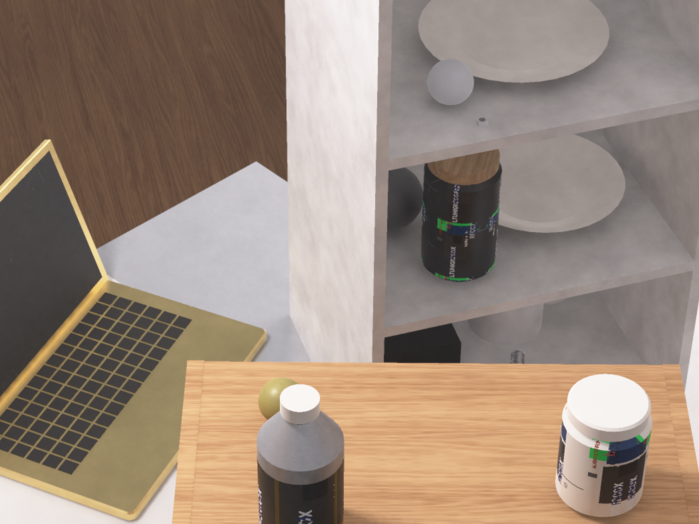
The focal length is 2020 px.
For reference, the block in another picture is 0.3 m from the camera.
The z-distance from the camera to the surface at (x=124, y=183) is 3.85 m.
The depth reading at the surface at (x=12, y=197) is 2.15 m.
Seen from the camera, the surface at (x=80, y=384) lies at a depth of 2.16 m.
